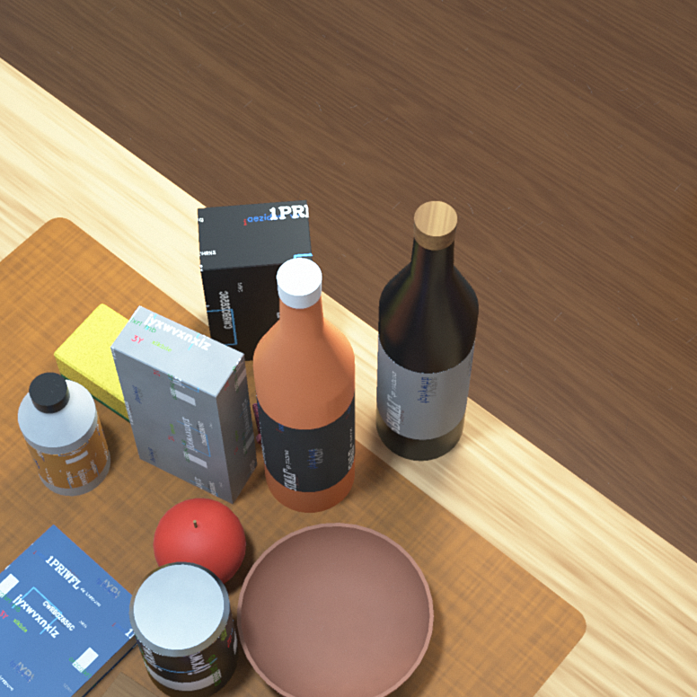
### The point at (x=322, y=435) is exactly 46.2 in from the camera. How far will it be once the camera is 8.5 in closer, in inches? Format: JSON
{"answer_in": 37.7}

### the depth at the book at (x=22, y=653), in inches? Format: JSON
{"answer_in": 47.4}

